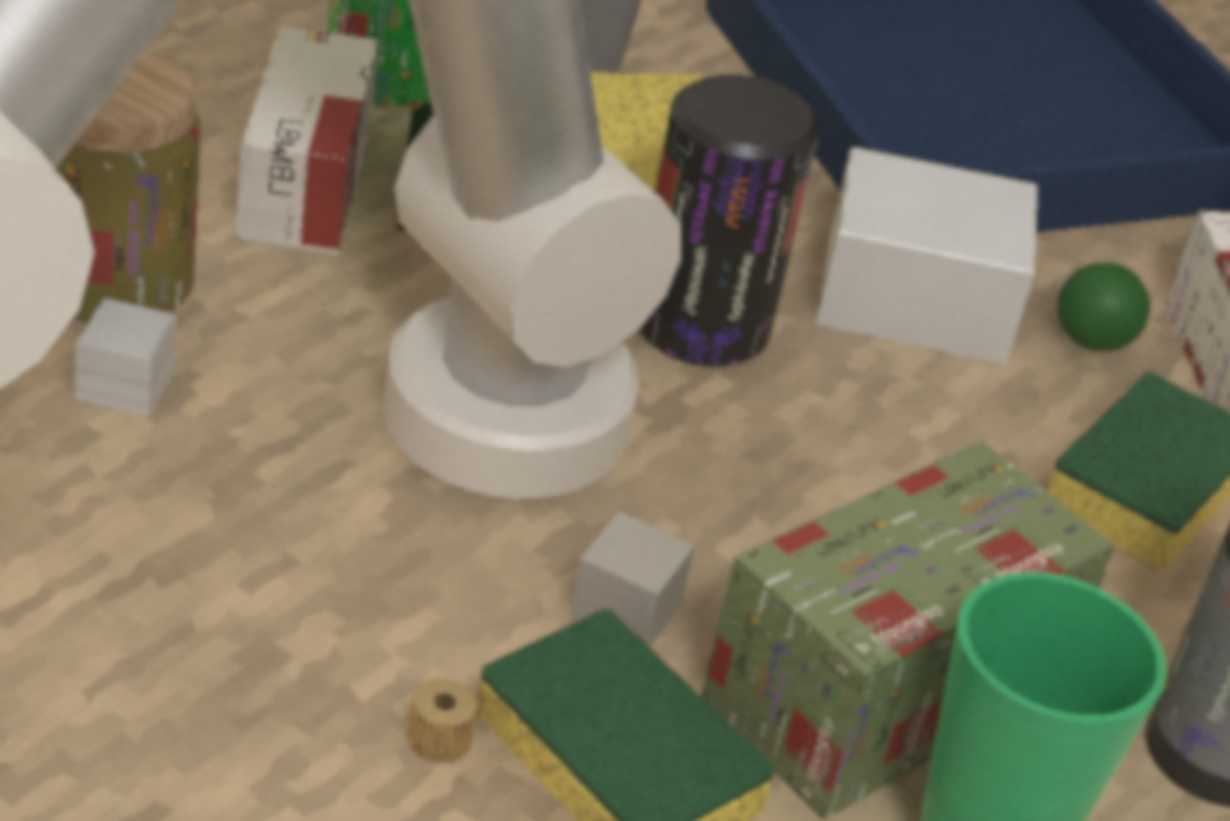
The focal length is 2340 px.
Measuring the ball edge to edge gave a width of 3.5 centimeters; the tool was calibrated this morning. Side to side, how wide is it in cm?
3.5 centimeters
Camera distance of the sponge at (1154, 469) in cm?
82.7 centimeters
